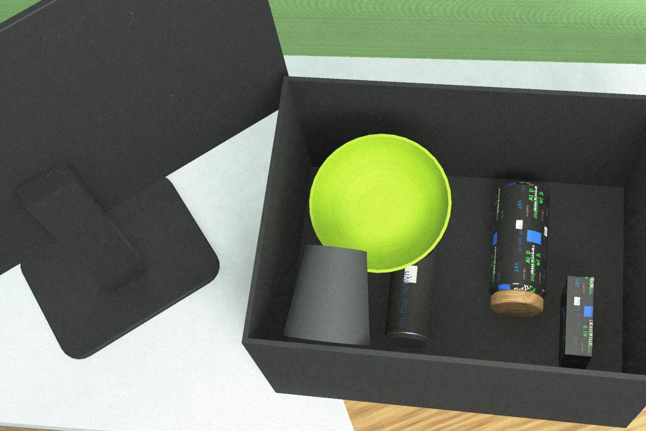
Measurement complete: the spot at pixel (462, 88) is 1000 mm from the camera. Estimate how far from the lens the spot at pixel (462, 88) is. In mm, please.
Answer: 1000 mm
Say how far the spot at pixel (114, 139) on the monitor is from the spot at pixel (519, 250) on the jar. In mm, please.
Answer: 448 mm
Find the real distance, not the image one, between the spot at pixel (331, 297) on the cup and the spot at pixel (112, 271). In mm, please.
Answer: 330 mm
